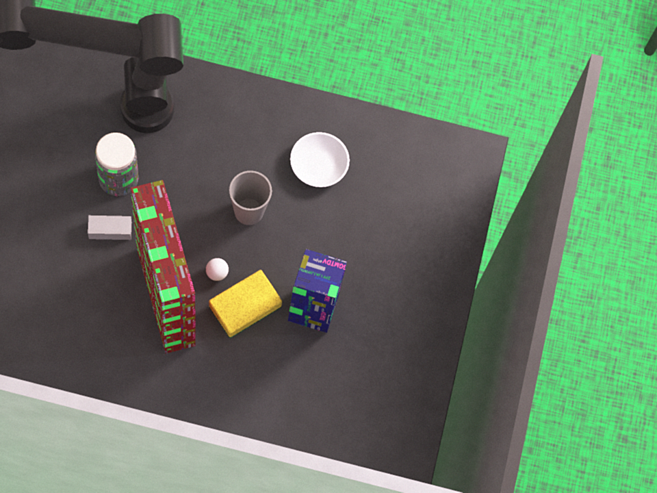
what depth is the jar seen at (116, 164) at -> Roughly 9.5 ft.
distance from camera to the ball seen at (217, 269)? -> 9.7 ft or so.
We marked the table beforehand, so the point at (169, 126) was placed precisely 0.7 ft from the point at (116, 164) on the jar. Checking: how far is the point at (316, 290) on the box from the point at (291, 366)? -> 0.7 ft
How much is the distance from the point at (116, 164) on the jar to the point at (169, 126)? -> The answer is 0.7 ft.
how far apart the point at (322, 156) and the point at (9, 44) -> I get 2 ft.
